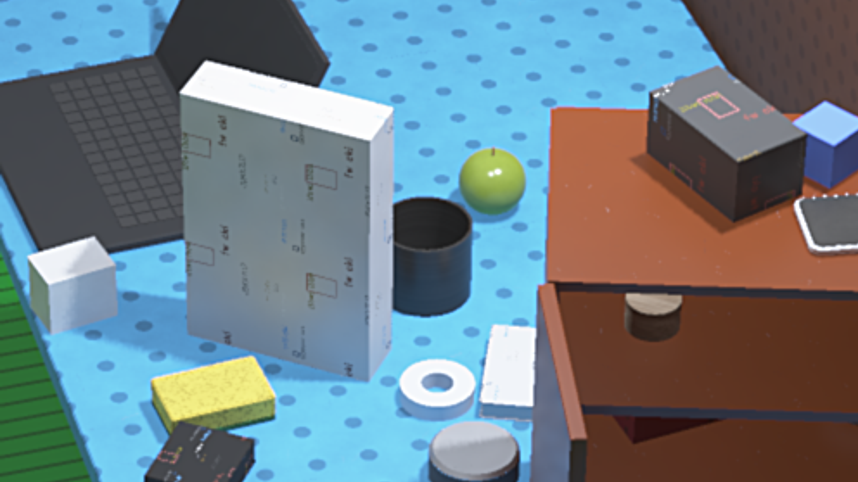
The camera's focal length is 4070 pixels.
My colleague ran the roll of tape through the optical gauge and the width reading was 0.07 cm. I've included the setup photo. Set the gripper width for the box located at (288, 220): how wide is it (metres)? 0.2 m
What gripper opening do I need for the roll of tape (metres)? 0.07 cm can't be right. It looks like about 0.07 m.
